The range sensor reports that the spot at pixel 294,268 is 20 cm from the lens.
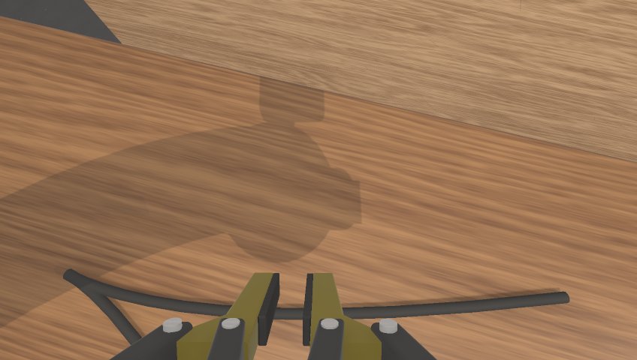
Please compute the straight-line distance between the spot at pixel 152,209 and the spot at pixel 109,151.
5.2 cm
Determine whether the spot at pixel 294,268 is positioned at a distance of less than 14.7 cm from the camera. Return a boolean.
false
